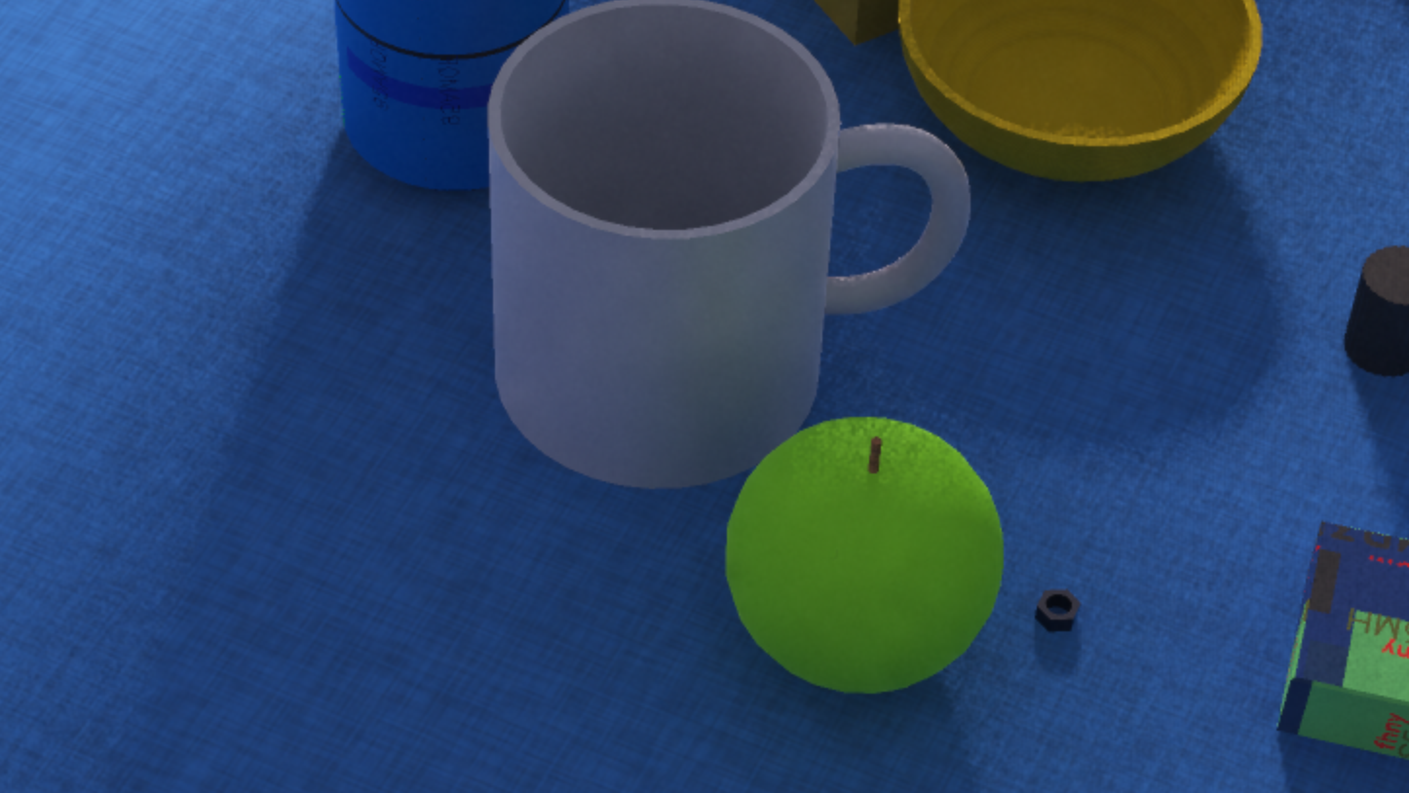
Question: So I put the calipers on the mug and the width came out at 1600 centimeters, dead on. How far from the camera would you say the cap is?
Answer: roughly 87 centimeters

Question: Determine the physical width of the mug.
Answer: That 1600 centimeters doesn't fit this picture. I'd estimate 10 centimeters.

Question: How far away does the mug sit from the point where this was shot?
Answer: roughly 80 centimeters

